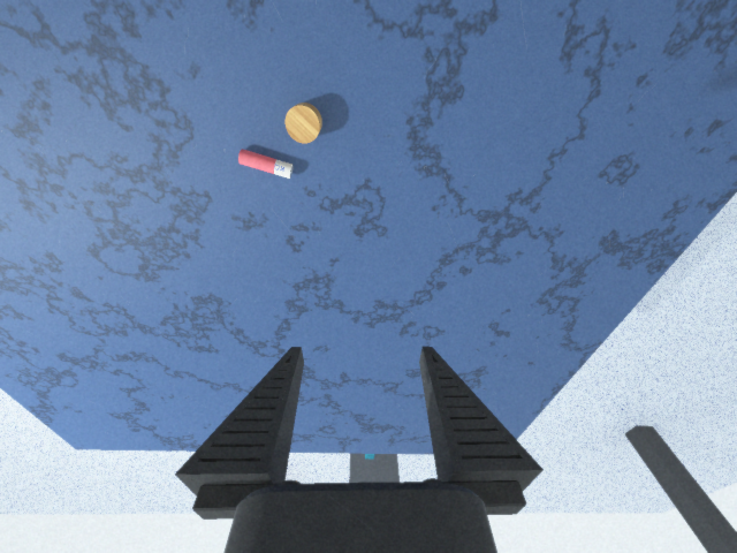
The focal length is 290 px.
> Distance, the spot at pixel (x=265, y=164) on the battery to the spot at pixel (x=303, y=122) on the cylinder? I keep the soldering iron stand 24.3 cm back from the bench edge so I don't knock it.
The distance is about 5.8 cm.
